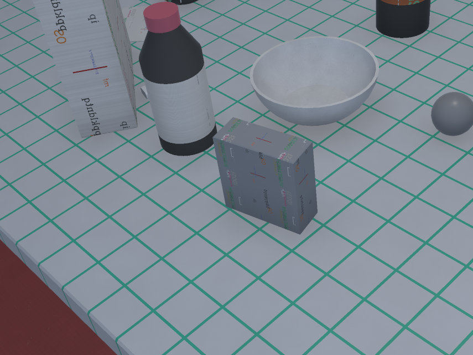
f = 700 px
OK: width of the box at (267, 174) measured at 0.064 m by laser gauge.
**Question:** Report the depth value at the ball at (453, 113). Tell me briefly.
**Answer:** Along the camera's viewing axis, the ball at (453, 113) is 0.475 m out.

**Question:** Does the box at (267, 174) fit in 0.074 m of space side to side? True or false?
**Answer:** true

